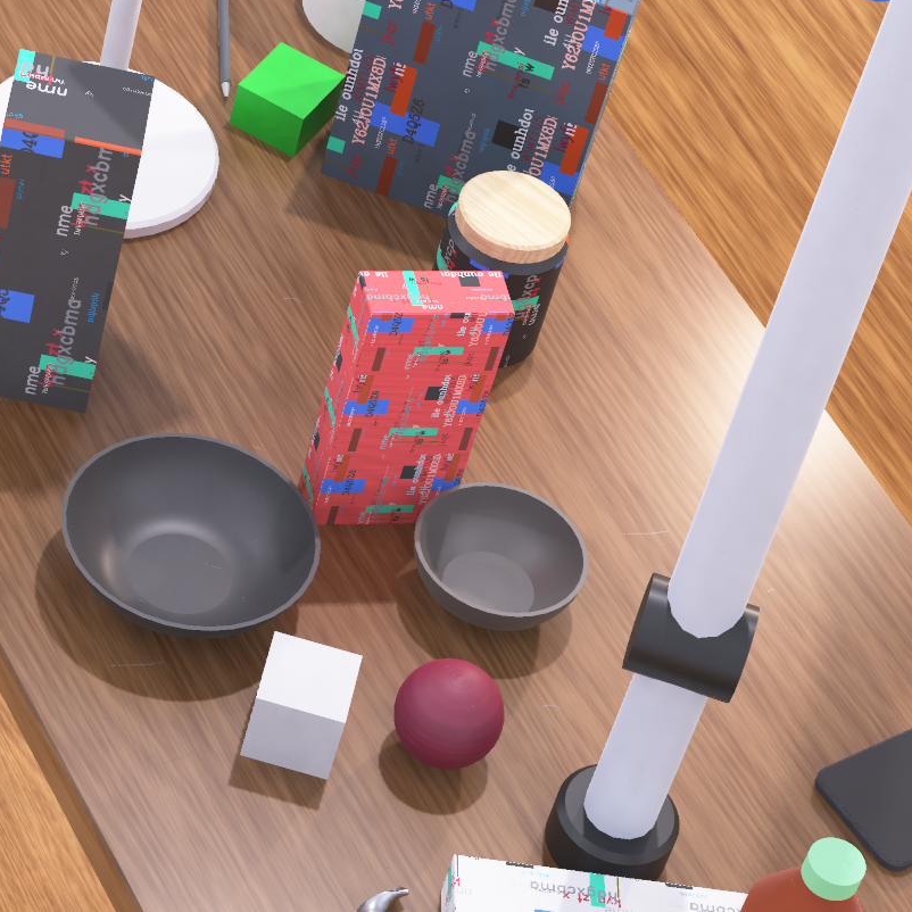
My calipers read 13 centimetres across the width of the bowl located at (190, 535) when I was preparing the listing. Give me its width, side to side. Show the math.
Physical span = 13.0 cm (your figure)
So the width is 13.0 cm.
